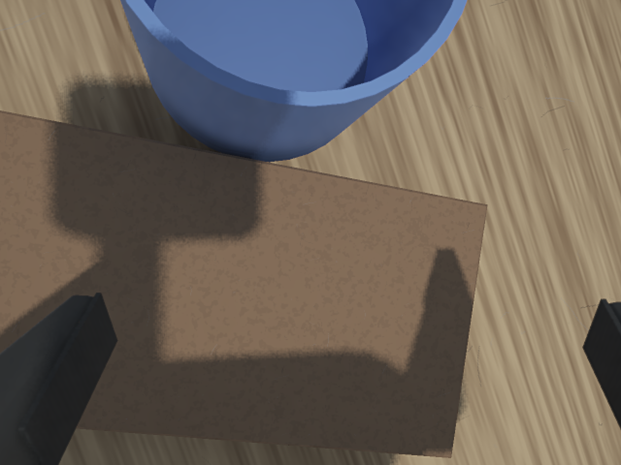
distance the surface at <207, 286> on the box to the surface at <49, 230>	4.8cm
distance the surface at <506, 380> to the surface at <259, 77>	15.1cm
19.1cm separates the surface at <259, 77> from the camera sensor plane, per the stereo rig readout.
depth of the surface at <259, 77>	19.1cm
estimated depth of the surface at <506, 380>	21.1cm
